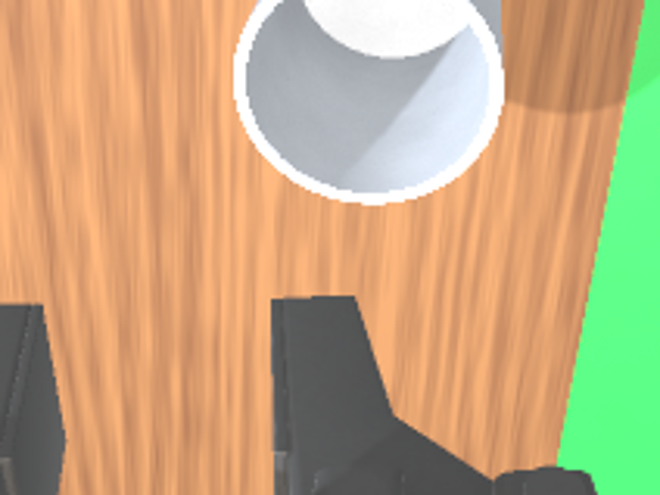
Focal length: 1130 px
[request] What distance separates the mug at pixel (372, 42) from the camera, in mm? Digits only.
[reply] 366
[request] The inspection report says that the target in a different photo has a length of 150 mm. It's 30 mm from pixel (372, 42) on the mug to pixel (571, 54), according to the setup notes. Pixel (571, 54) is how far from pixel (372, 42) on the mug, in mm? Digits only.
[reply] 30
